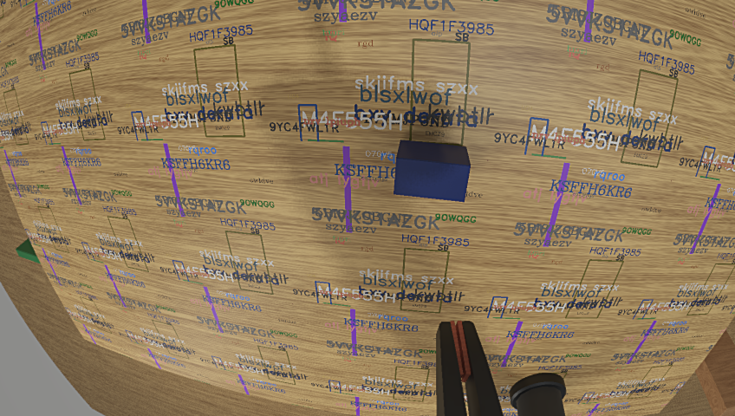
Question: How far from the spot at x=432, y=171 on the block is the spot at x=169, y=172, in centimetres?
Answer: 30.5

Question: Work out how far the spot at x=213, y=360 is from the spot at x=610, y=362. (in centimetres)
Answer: 65.9

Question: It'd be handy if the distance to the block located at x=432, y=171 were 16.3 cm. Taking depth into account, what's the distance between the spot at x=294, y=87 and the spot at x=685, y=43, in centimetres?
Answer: 38.2

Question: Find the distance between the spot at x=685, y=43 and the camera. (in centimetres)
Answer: 23.7

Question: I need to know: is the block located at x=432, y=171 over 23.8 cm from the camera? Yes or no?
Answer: Yes

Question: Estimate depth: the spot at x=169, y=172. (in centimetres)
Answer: 40

